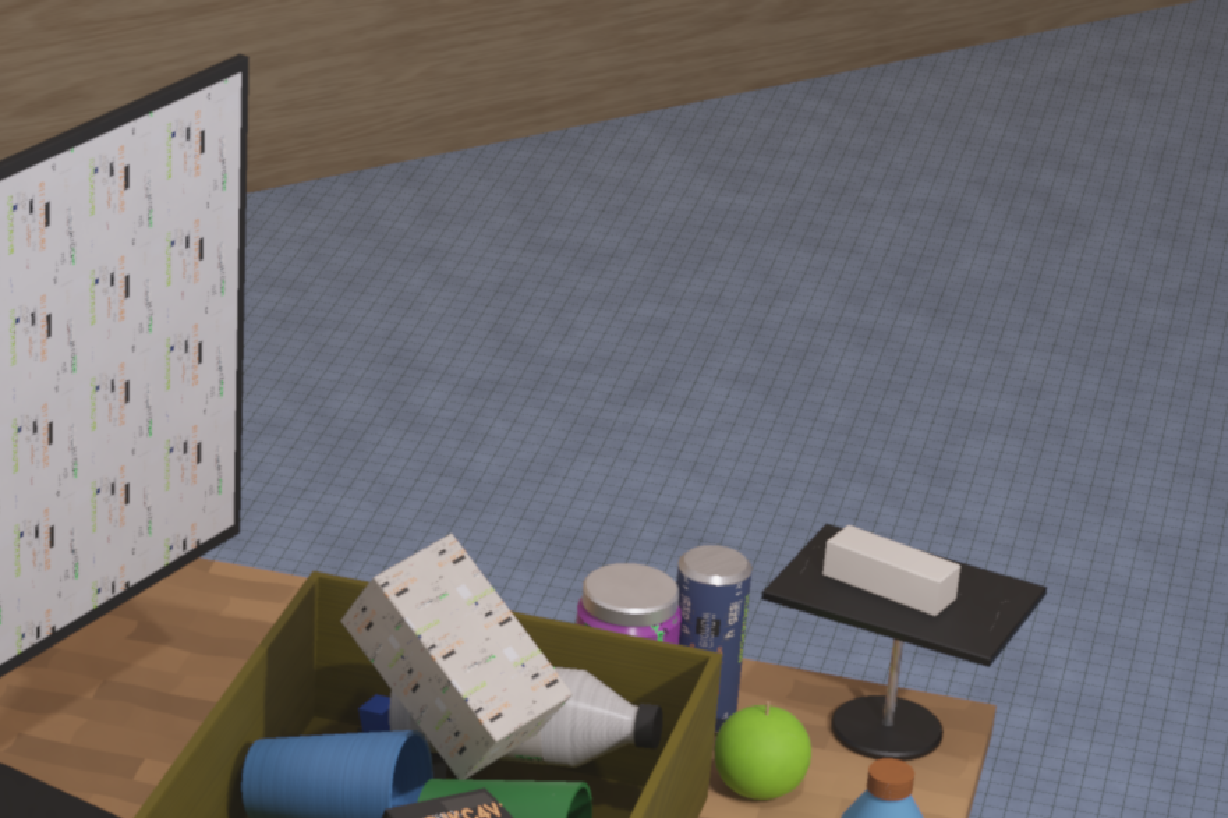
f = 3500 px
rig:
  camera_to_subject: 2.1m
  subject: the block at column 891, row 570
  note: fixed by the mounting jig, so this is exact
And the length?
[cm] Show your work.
Depth = 210.0 cm (as stated)
Opposite edges: (827, 547), (955, 593)
Span in pixels = sqrt((955 - 827)^2 + (593 - 547)^2) = 136 px
Actual span = depth * span in pixels / focal length = 210.0 * 136 / 3500 = 8.2 cm
